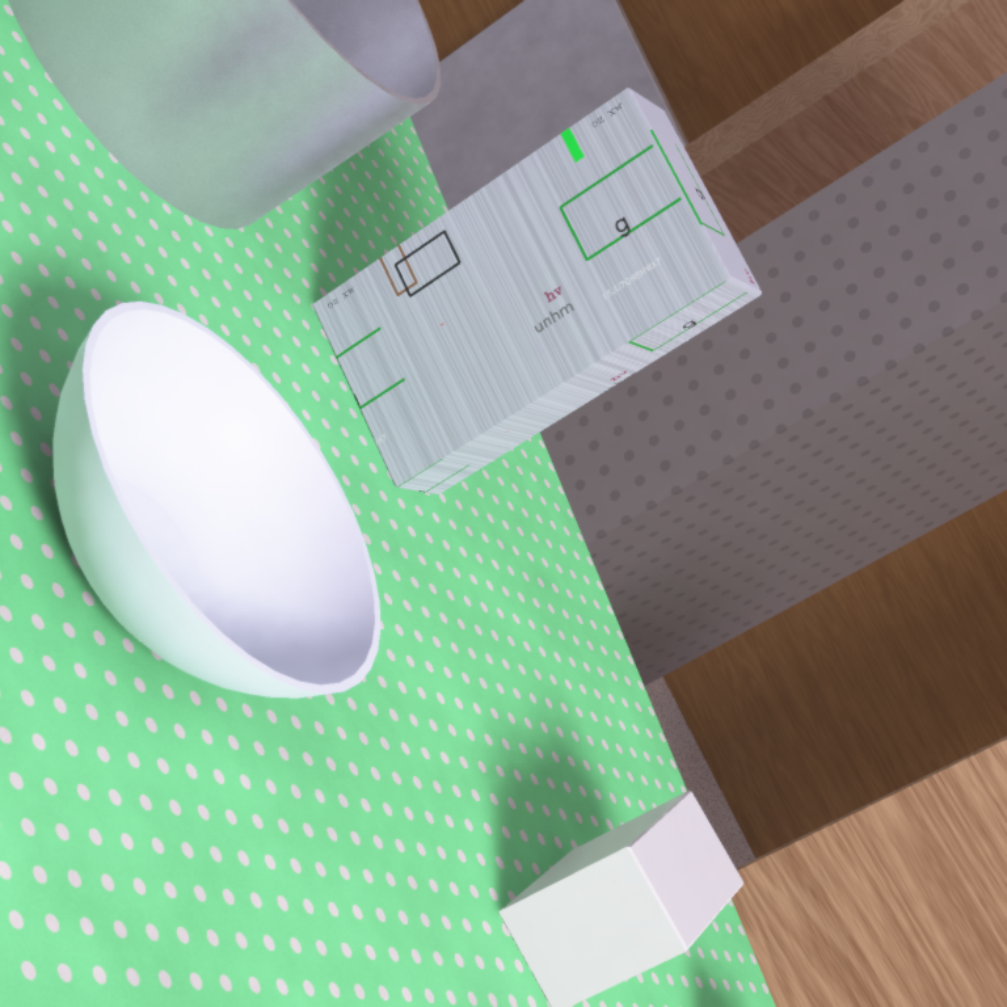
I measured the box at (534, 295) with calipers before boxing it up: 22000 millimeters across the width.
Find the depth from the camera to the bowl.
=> 699 millimeters
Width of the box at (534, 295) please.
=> About 97 millimeters, going by the photo. Is 22000 millimeters a typo?
